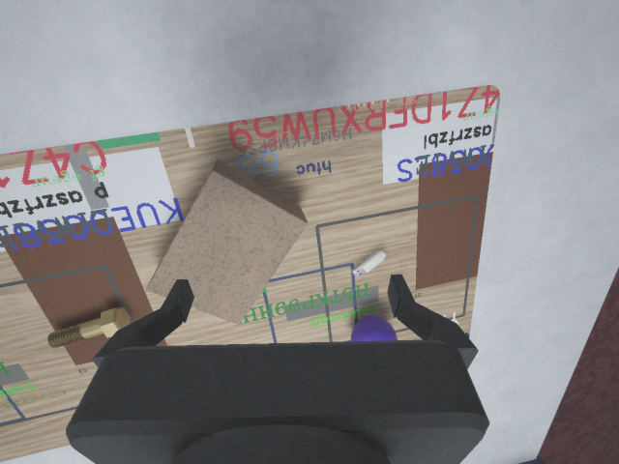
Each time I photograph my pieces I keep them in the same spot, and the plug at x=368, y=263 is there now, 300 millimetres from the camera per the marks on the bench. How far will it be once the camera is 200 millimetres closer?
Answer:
100 millimetres
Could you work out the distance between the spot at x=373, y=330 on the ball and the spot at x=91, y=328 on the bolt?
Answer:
251 millimetres
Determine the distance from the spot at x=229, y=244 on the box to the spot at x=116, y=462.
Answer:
156 millimetres
